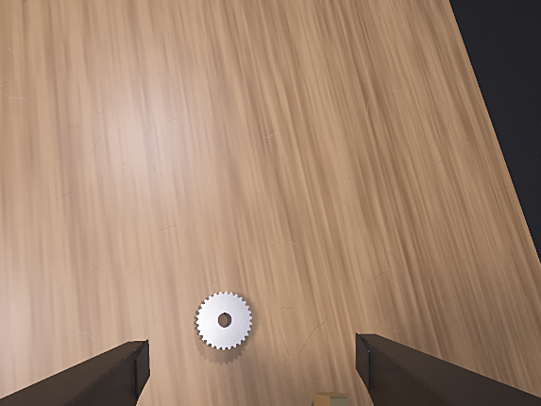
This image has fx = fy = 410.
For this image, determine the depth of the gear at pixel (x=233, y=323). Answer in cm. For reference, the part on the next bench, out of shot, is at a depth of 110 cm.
Roughly 22.2 cm
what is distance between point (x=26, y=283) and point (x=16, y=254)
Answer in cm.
Roughly 1.6 cm
